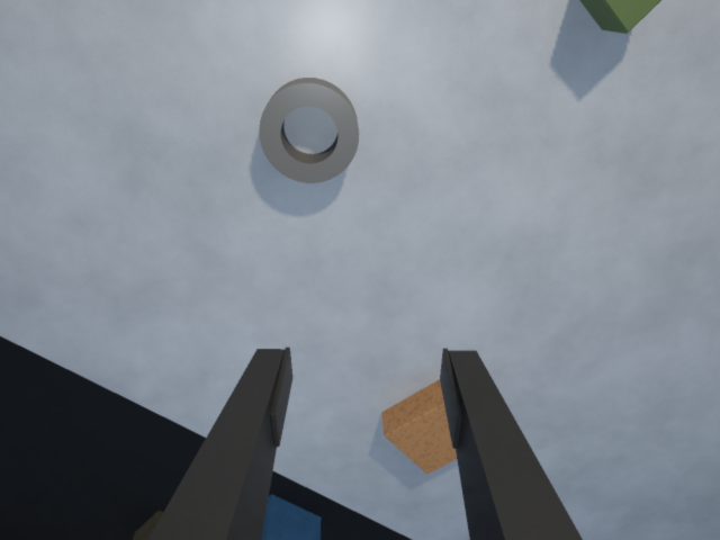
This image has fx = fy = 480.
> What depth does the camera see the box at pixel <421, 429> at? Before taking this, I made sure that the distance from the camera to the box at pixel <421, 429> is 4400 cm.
About 38.1 cm, going by the photo. Is 4400 cm a typo?
